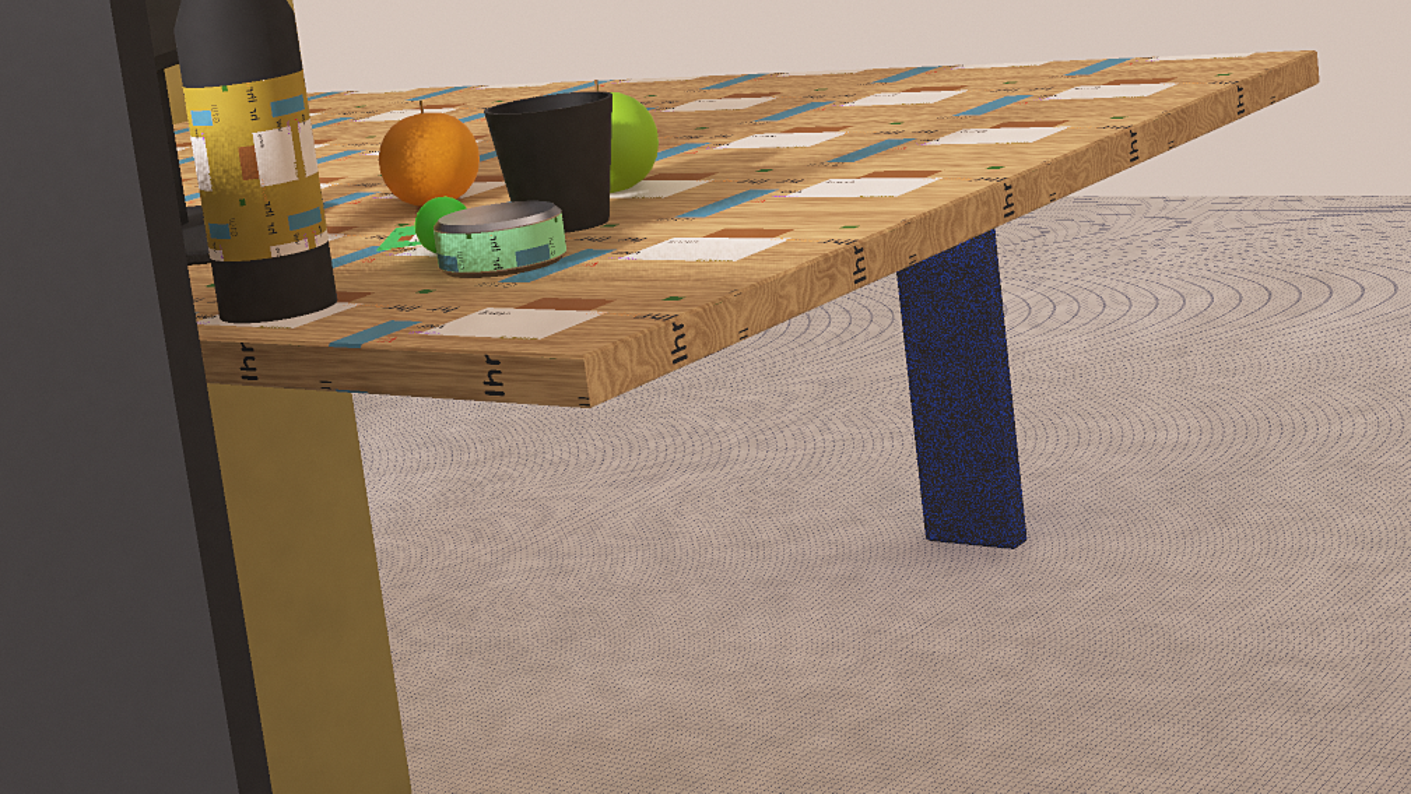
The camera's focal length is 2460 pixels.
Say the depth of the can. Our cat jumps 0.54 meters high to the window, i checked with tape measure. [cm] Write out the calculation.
True span ≈ 8.2 cm
Edge pixels: (437, 248), (563, 230)
Apparent span = √((563 − 437)² + (248 − 230)²) = 127 px
Depth = focal length × true span ÷ apparent span = 2460 × 8.2 ÷ 127 = 158.8 cm
